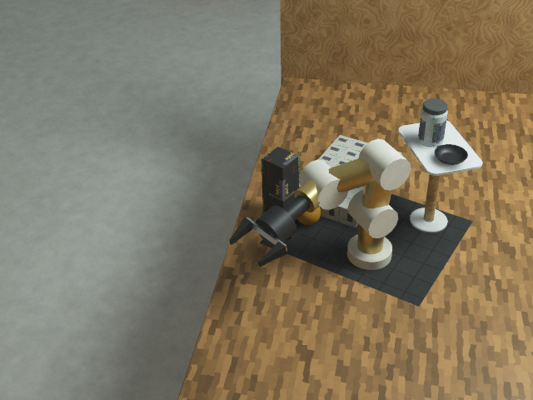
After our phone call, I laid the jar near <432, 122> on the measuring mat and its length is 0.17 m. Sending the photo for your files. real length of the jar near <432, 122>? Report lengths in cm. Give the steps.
Physical size ~ 17.0 cm (given)
So the length is 17.0 cm.
